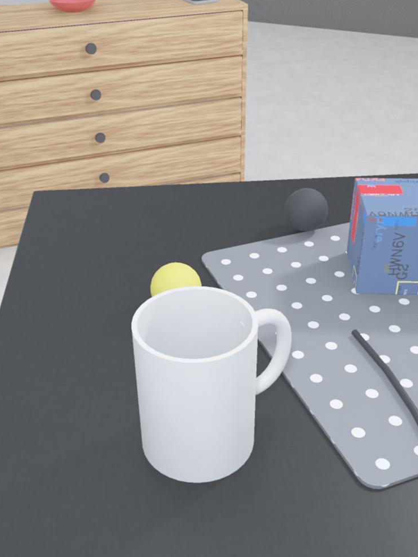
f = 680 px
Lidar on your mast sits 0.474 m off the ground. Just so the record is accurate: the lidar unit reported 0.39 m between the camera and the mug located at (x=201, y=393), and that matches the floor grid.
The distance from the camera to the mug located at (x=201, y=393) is 0.39 m.
